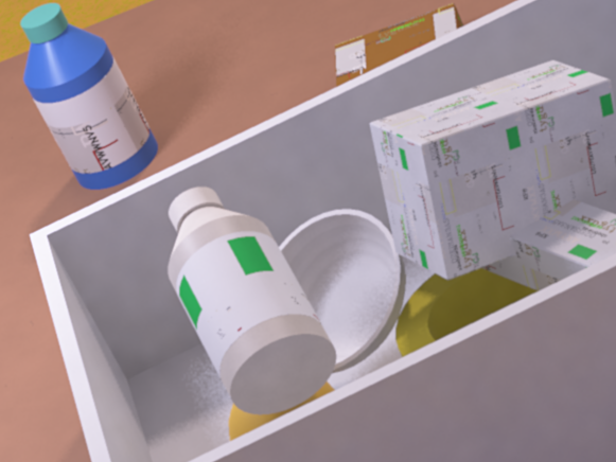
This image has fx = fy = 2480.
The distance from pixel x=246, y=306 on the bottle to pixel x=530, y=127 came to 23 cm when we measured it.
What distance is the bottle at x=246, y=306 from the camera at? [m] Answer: 1.67 m from the camera.
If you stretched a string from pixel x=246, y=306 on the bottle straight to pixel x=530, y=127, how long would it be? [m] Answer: I get 0.23 m.
